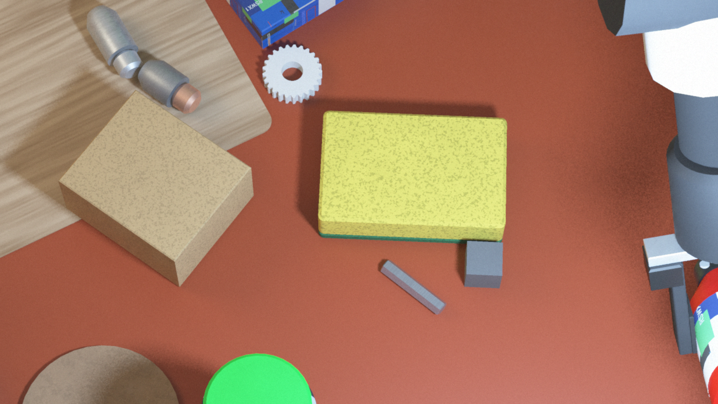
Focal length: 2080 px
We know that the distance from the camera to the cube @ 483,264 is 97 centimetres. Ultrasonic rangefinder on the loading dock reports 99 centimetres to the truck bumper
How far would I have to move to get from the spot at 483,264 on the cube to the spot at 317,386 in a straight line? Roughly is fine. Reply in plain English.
10 centimetres
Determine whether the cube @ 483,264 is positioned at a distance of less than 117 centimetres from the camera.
yes
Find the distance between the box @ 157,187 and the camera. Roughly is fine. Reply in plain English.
It's 96 centimetres away.
